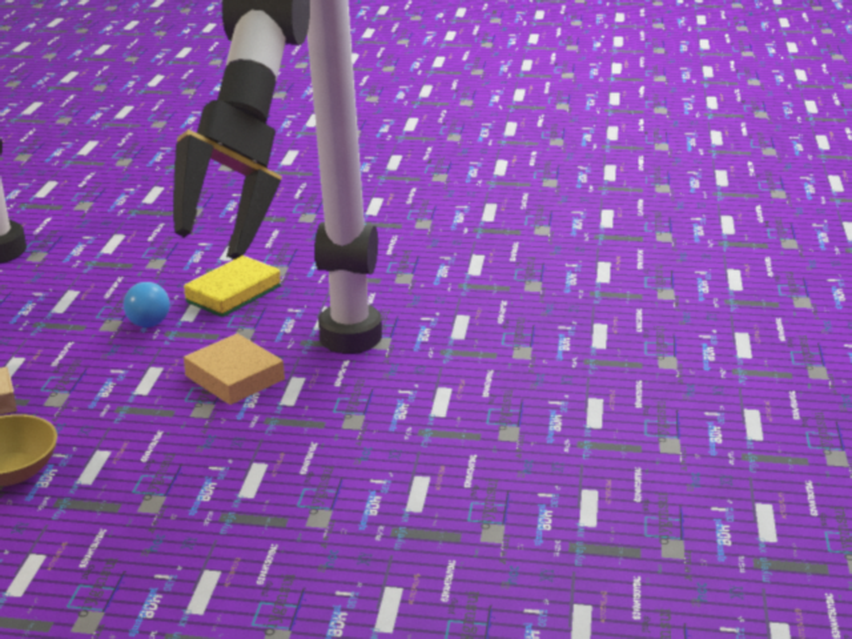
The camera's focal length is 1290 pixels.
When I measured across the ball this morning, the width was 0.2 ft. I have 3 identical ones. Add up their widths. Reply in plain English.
It works out to 0.6 ft.
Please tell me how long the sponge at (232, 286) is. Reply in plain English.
0.4 ft end to end.
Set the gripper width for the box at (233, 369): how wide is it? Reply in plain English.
0.3 ft
